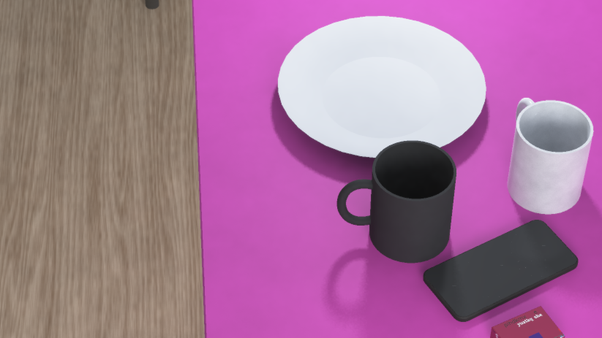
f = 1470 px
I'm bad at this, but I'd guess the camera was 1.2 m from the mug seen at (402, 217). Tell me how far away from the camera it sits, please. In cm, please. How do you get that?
Physical span ≈ 12.5 cm
Endpoints: (371, 240), (452, 160)
Span in the image = √((452 − 371)² + (240 − 160)²) = 114 px
Distance = focal length × physical span / span in the image = 1470 × 12.5 / 114 = 161.2 cm
